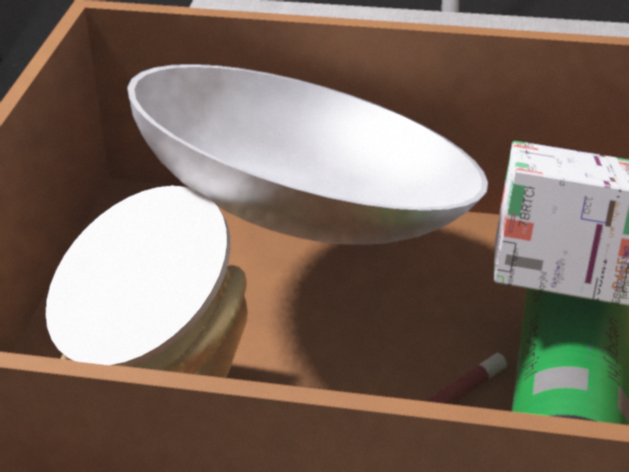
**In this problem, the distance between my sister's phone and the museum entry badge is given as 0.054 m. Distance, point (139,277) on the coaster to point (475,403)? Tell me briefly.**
Roughly 0.182 m.

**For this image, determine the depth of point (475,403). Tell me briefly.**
Roughly 0.666 m from the viewpoint.

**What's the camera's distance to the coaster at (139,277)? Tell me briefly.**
Roughly 0.598 m from the viewpoint.

